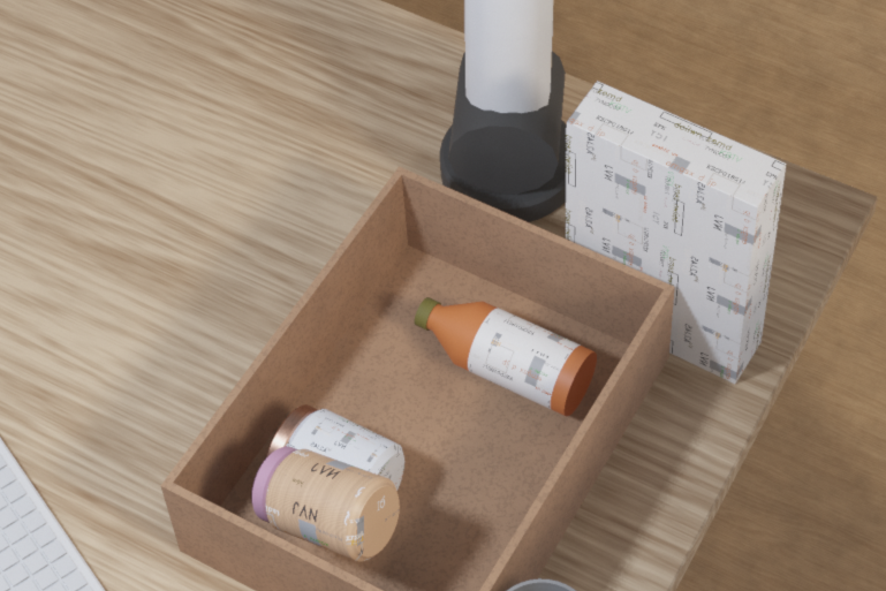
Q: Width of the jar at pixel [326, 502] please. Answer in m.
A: 0.07m.
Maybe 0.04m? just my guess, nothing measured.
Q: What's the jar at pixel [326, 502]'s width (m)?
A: 0.07m.
